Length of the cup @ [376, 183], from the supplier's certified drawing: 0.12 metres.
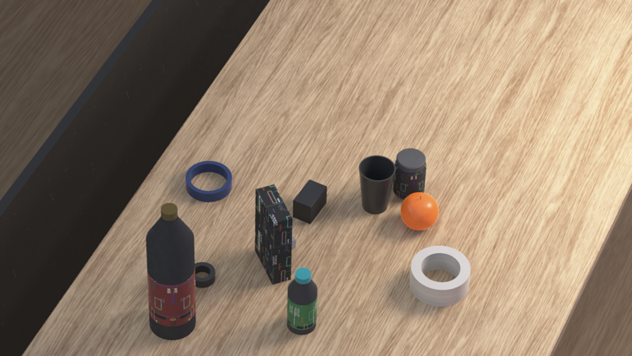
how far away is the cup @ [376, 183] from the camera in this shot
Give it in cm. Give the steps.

True span ≈ 12.0 cm (your figure)
Opposite edges: (377, 155), (377, 213)
Span in the image = 213 - 155 = 58 px
Focal length ≈ 2200 px
Distance = focal length · true span / span in the image = 2200 · 12.0 / 58 = 455.2 cm
